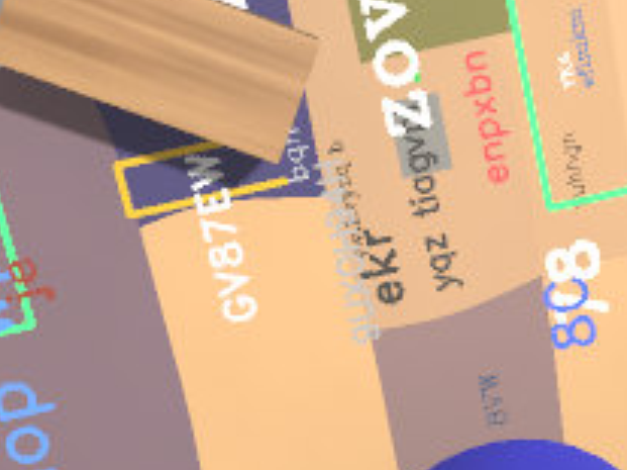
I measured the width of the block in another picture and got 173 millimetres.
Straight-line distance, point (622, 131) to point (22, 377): 165 millimetres.
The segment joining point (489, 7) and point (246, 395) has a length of 117 millimetres.
